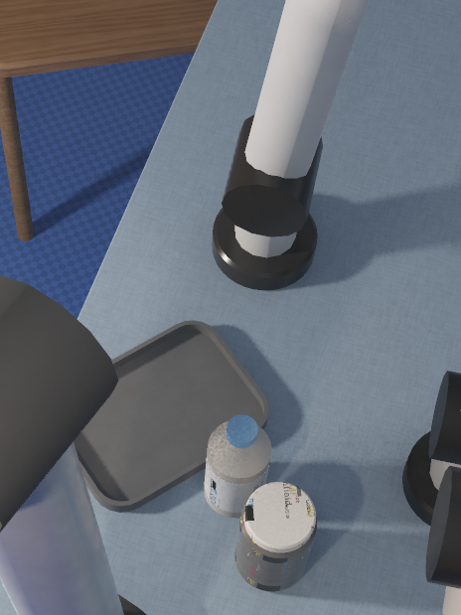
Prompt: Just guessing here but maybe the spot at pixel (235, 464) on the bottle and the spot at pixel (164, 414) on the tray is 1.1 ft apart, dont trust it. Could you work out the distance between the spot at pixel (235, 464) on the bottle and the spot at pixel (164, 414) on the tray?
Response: 0.6 ft

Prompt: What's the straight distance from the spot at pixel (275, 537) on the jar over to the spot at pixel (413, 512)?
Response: 0.7 ft

